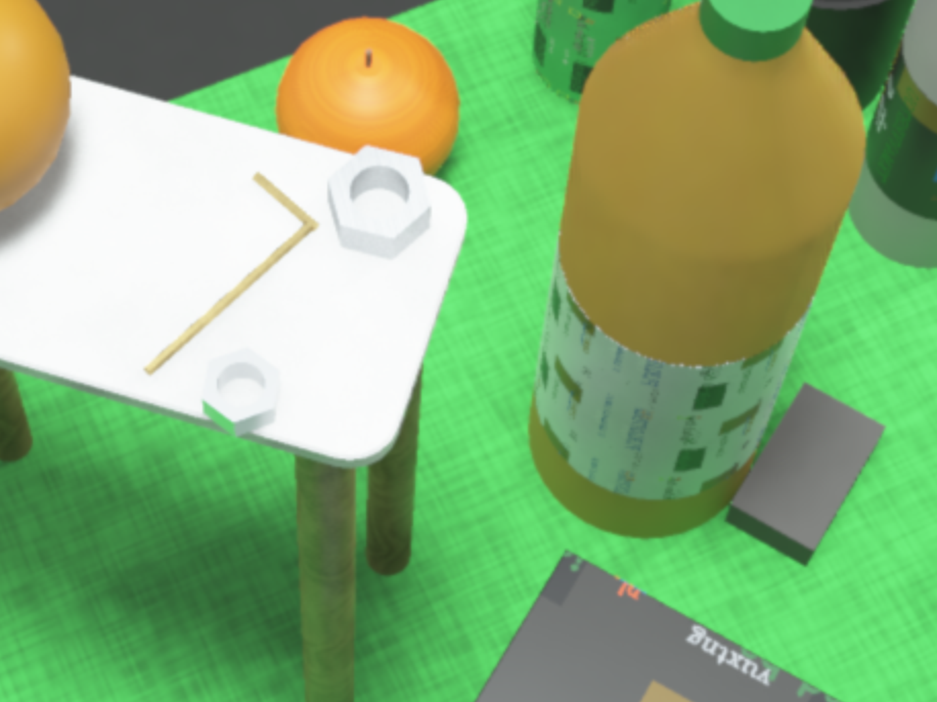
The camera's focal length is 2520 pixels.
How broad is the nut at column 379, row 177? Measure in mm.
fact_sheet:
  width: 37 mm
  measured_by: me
37 mm
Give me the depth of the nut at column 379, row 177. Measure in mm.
Approximately 959 mm
